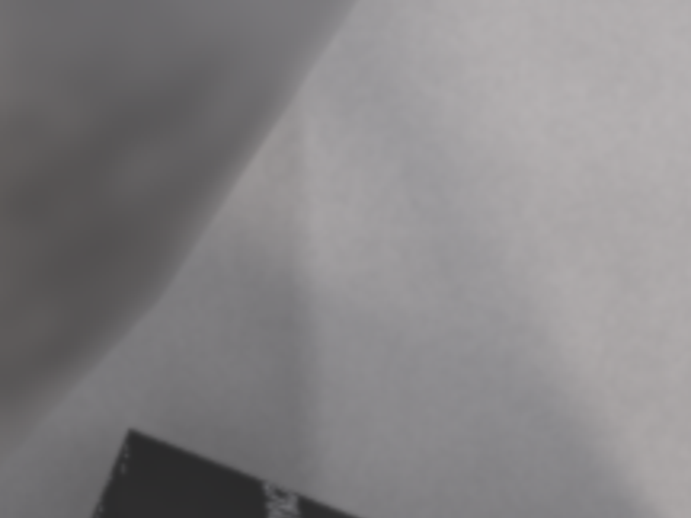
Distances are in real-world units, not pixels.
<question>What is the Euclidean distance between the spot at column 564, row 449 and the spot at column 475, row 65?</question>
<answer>Around 3.5 cm.</answer>
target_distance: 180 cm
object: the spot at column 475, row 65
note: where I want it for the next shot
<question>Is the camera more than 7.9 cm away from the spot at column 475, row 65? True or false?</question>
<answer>True.</answer>
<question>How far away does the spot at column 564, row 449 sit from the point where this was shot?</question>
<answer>Around 13.1 cm.</answer>
